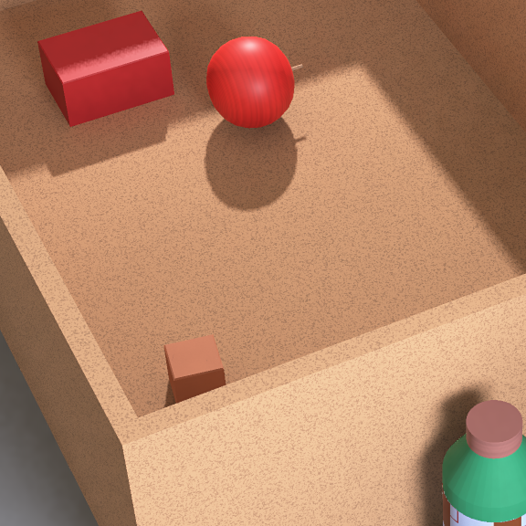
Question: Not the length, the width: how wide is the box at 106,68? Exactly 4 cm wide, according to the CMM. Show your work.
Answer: Physical size = 4.0 cm (as stated)
So the width is 4.0 cm.
